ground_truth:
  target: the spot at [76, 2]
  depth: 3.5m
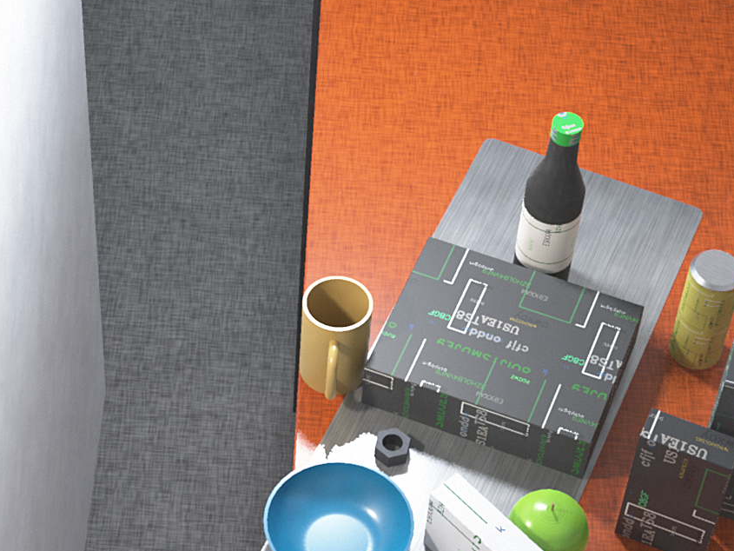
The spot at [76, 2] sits 3.5m from the camera.
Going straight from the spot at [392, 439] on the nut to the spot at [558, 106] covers 0.7m.
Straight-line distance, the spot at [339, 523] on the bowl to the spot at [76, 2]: 1.19m.
